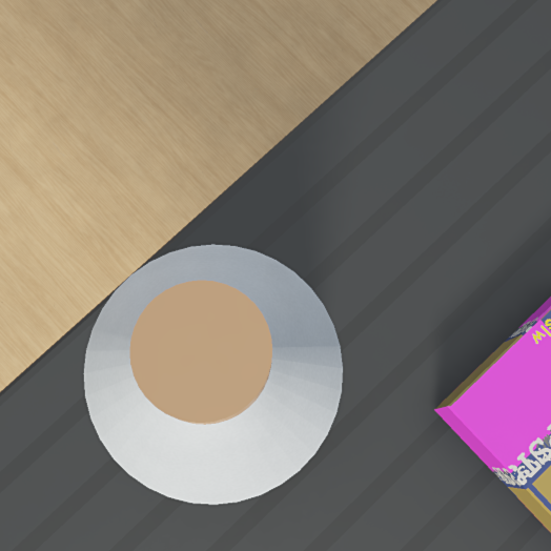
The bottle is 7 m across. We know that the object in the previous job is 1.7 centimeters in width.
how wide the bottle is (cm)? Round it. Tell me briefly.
7 m can't be right. It looks like about 7 centimeters.
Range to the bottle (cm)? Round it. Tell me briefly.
It's about 20 centimeters away.
